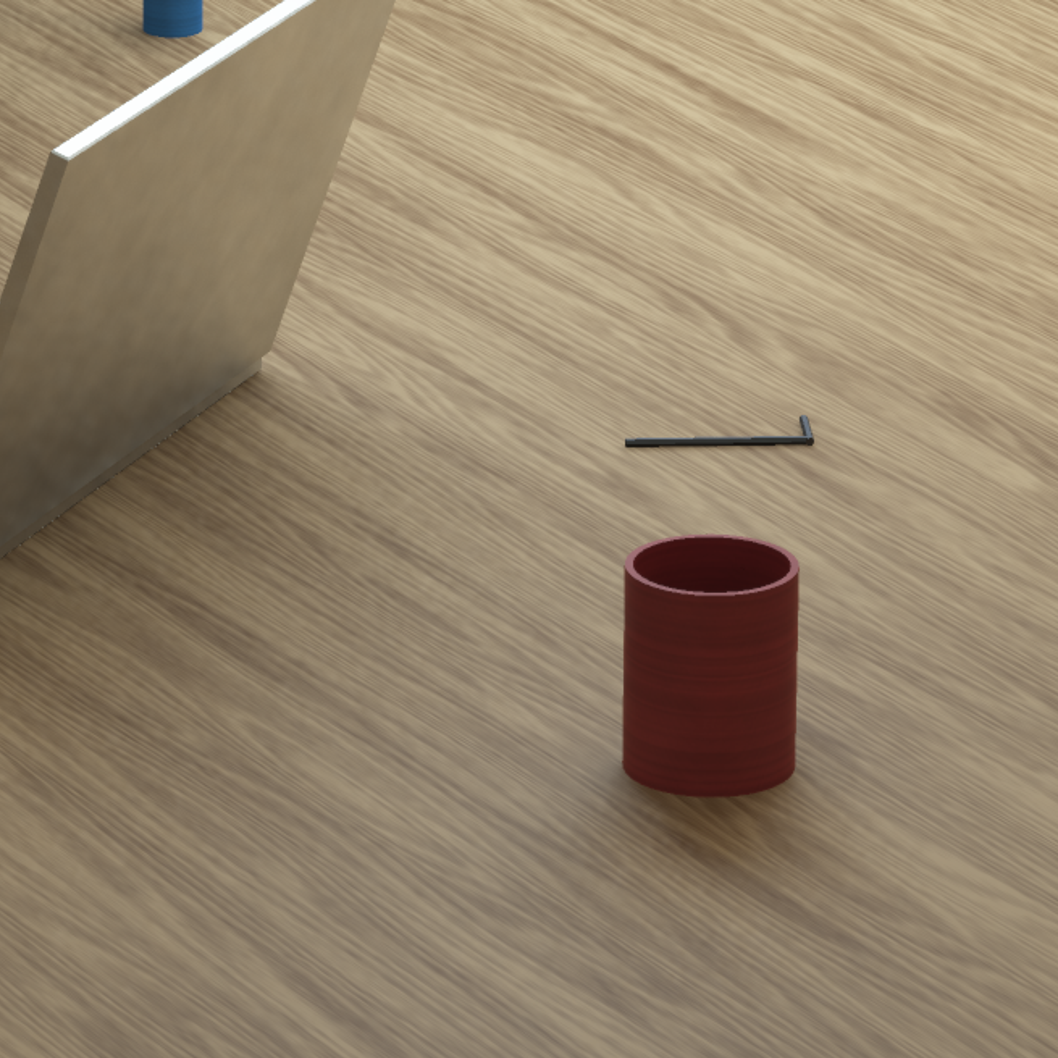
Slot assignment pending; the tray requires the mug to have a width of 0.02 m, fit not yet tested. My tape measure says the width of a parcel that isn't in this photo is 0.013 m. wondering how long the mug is 0.1 m.
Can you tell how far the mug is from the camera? 3.38 m.
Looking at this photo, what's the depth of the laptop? 3.57 m.
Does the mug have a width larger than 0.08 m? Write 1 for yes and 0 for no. 0
